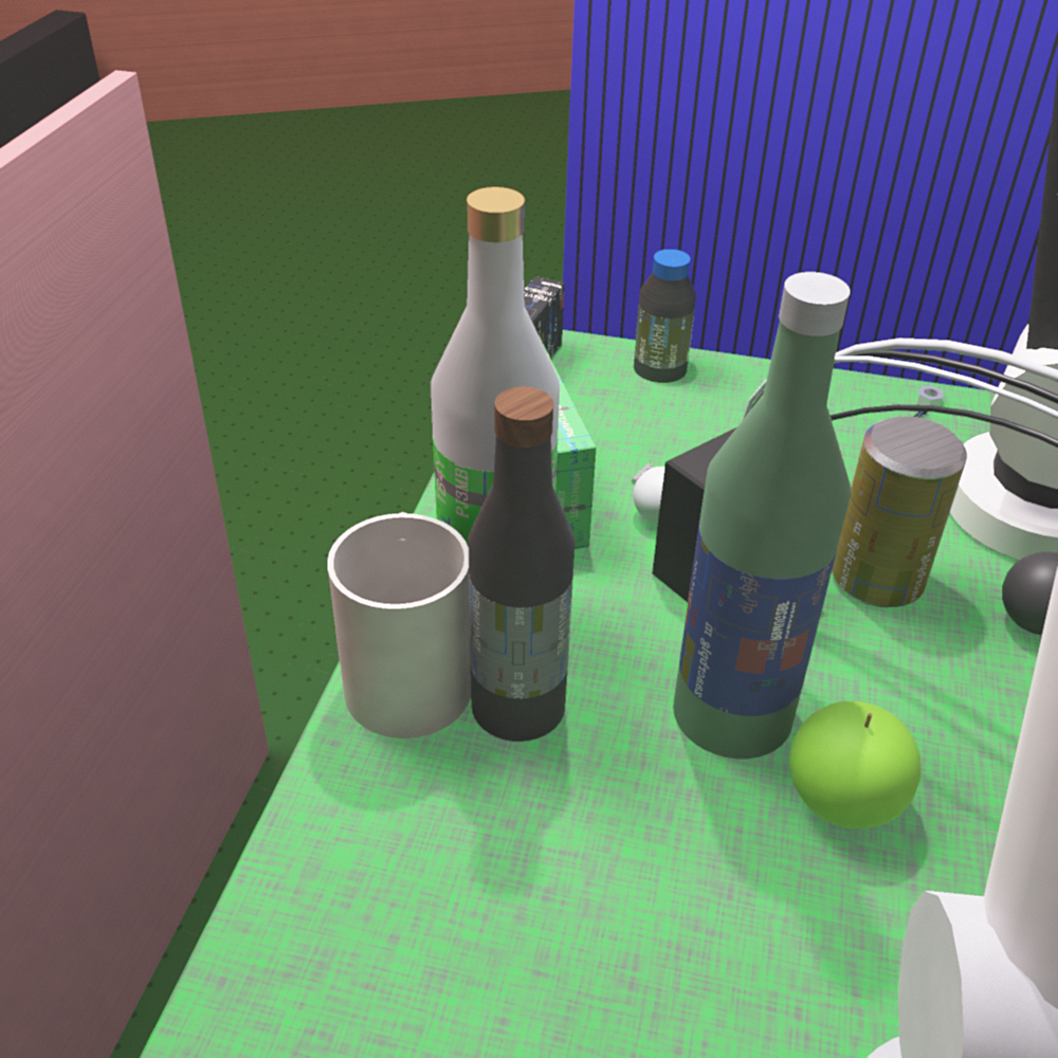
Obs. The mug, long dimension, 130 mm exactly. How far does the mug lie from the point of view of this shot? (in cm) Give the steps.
Physical size ≈ 13.0 cm (your figure)
Opposite edges: (397, 514), (401, 737)
Size in pixels = sqrt((401 - 397)^2 + (737 - 514)^2) = 223 px
Focal length ≈ 1180 px
Depth = focal length * physical size / size in pixels = 1180 * 13.0 / 223 = 68.8 cm
